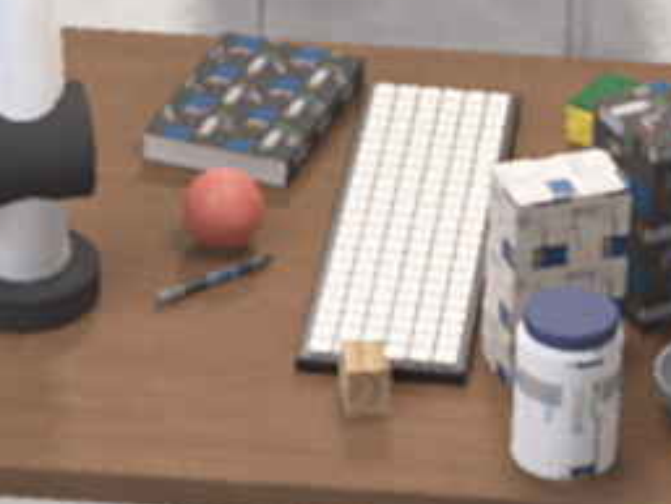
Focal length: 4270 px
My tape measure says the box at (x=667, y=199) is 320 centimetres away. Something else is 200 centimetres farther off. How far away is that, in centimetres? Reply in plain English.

It works out to 520 centimetres.

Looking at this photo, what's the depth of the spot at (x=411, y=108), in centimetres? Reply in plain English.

Along the camera's viewing axis, the spot at (x=411, y=108) is 351 centimetres out.

